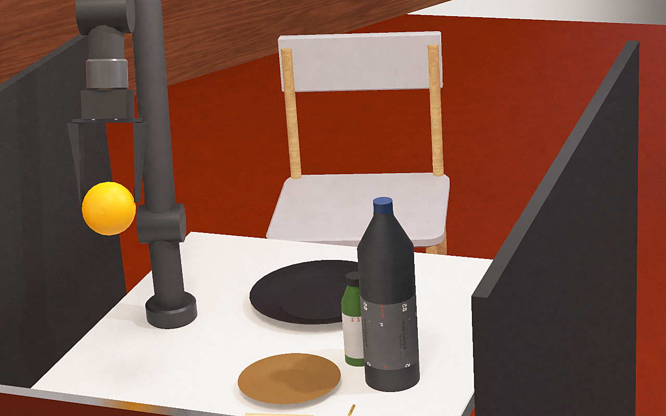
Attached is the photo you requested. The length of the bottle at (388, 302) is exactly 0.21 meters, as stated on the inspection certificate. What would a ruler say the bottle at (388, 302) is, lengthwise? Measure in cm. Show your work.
Real size ≈ 21.0 cm (from the question)
So the length is 21.0 cm.
